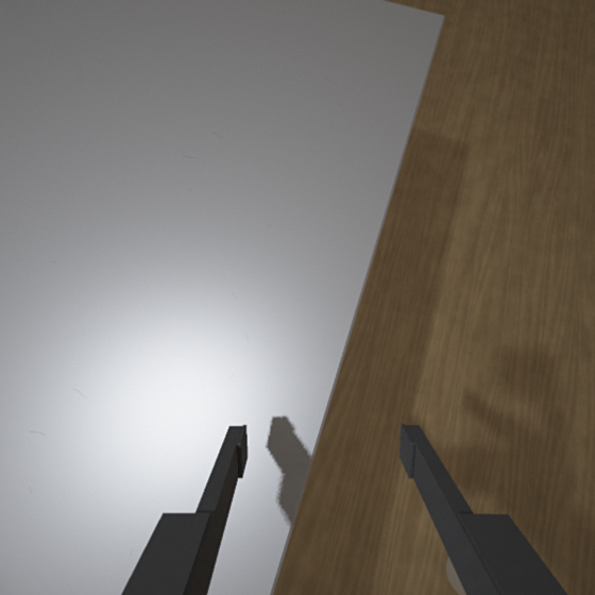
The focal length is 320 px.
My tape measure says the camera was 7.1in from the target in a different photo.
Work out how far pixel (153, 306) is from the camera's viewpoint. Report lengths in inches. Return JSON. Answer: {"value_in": 9.2}
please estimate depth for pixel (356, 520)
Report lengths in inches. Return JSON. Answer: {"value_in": 30.2}
